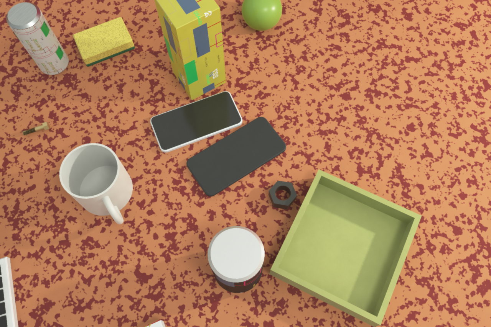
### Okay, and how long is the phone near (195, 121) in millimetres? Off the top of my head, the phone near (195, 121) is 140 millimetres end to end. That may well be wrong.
Estimated 145 millimetres.

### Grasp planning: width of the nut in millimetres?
Looks like 43 millimetres.

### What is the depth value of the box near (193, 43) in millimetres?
It's 696 millimetres away.

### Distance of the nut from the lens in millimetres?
Around 748 millimetres.

